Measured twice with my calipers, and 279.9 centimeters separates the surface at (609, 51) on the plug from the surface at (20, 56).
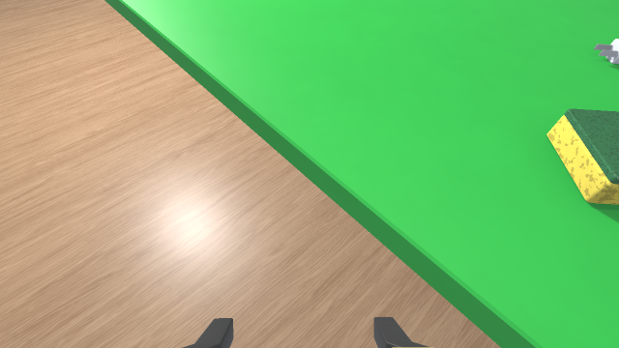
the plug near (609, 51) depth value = 39.6 centimeters
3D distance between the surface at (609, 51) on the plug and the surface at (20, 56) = 279.9 centimeters
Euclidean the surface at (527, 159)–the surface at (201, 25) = 41.2 centimeters
